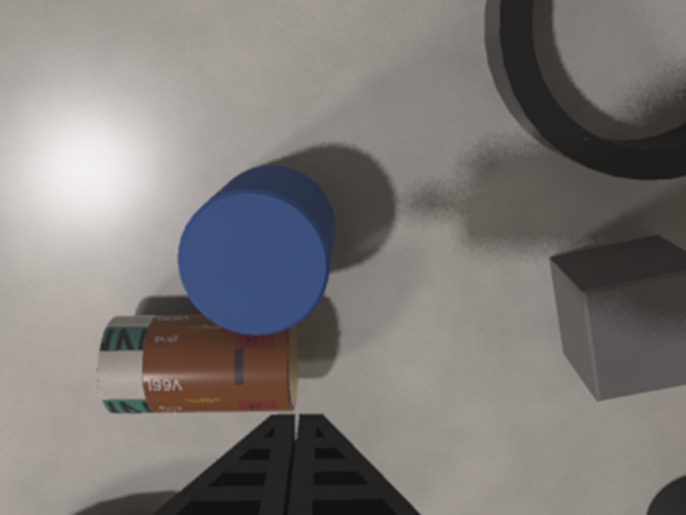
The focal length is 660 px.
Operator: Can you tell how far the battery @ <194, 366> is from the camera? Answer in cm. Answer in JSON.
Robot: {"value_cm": 20.7}
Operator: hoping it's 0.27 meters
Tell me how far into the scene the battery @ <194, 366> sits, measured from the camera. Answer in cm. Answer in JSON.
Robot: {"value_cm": 20.7}
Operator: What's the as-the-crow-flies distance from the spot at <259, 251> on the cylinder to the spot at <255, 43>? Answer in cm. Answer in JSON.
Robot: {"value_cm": 7.2}
